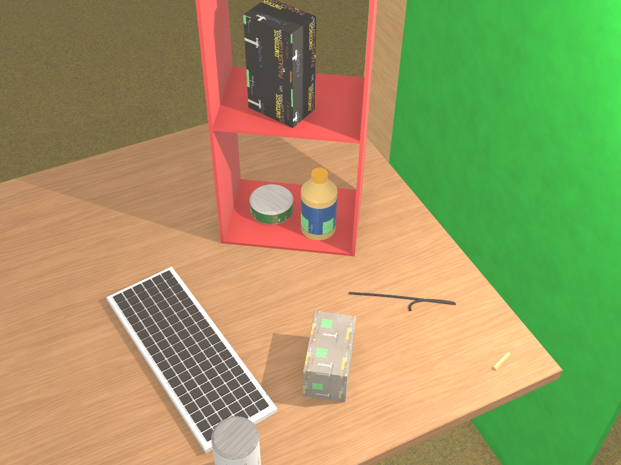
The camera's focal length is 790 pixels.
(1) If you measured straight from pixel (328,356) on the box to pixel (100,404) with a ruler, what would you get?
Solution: About 0.37 meters.
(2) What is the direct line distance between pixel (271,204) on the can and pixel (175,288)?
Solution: About 0.25 meters.
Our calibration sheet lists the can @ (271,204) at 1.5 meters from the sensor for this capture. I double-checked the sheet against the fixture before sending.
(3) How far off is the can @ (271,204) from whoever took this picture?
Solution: 1.5 meters.
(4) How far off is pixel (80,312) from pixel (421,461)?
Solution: About 1.09 meters.
